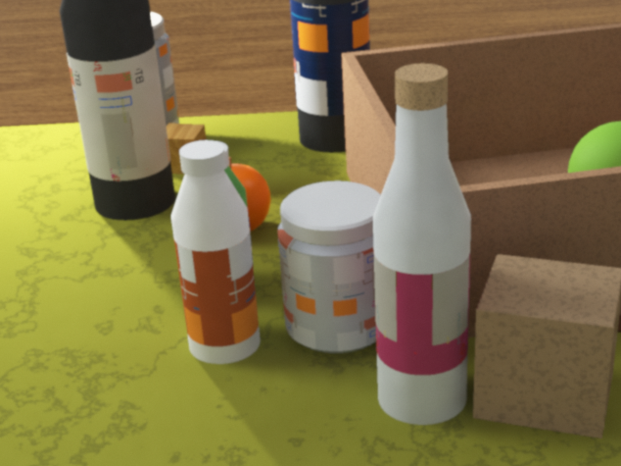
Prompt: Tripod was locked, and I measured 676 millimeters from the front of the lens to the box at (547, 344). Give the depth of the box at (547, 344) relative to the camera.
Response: 676 millimeters

